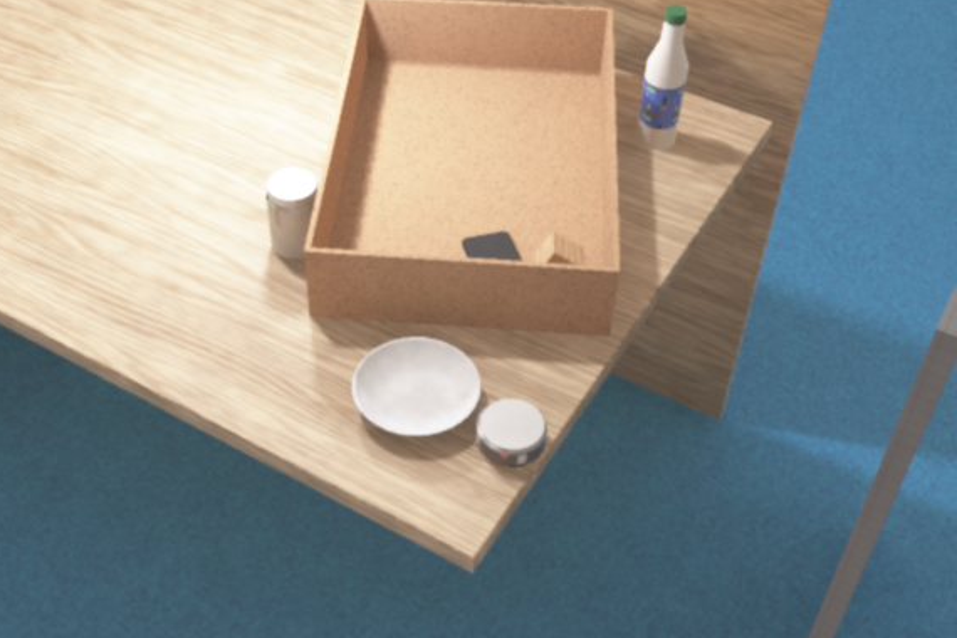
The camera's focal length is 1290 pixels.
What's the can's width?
I'd say 0.08 meters.
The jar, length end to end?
Looks like 0.12 meters.
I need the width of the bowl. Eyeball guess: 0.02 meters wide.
It's about 0.16 meters across.
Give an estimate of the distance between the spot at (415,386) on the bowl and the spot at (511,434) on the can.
Looks like 0.16 meters.
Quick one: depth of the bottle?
1.9 meters, roughly.
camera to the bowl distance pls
About 1.63 meters.
